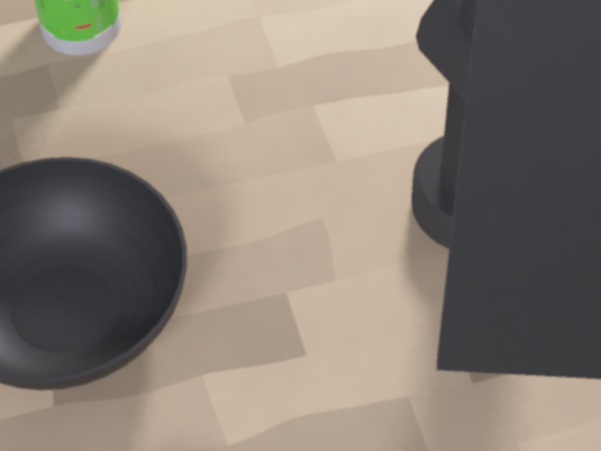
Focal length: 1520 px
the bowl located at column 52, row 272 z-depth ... 40.1 inches
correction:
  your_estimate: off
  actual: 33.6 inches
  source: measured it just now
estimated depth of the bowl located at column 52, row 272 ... 33.6 inches
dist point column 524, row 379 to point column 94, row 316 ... 9.3 inches
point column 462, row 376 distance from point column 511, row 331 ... 5.1 inches
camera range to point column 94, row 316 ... 32.9 inches
